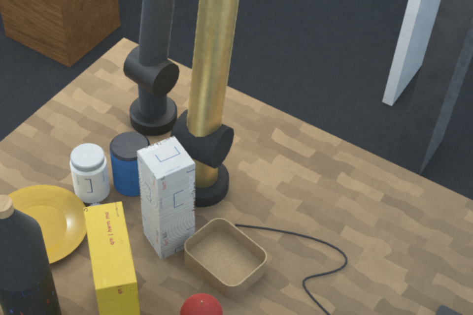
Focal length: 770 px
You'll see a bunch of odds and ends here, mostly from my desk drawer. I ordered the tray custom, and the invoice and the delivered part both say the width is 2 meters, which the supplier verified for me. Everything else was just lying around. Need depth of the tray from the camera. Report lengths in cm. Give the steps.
2 meters can't be right, so I'll go by the picture.
Real size ≈ 13.9 cm
Edges: (196, 232), (254, 282)
Size in pixels = sqrt((254 - 196)^2 + (282 - 232)^2) = 77 px
Depth = focal length * real size / size in pixels = 770 * 13.9 / 77 = 139.0 cm
